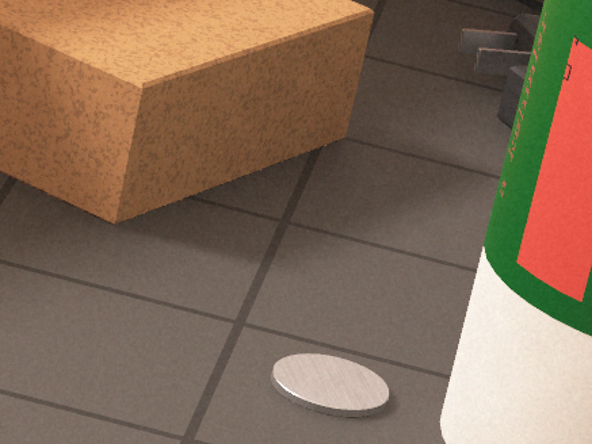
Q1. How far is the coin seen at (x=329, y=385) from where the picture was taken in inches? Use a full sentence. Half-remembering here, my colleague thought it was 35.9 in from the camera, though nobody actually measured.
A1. The distance from the camera to the coin seen at (x=329, y=385) is 29.5 in.

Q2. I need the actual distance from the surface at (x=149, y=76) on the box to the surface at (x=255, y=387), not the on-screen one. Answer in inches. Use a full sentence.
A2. The 3D distance between the surface at (x=149, y=76) on the box and the surface at (x=255, y=387) comes to 3.4 in.

